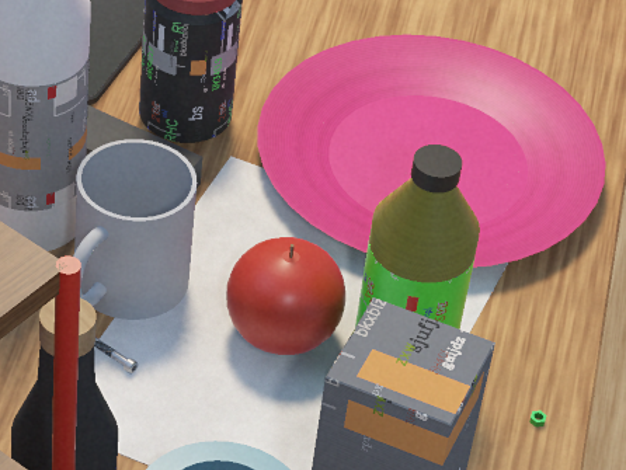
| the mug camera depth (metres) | 1.45 |
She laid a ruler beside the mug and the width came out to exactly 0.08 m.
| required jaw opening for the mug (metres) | 0.08 |
